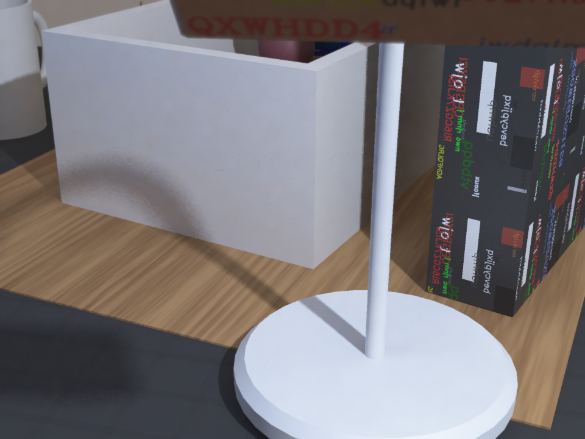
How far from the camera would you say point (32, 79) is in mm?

About 717 mm

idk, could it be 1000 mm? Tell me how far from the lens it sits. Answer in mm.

About 717 mm

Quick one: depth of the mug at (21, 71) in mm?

About 704 mm

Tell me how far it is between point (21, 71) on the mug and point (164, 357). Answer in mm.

About 379 mm

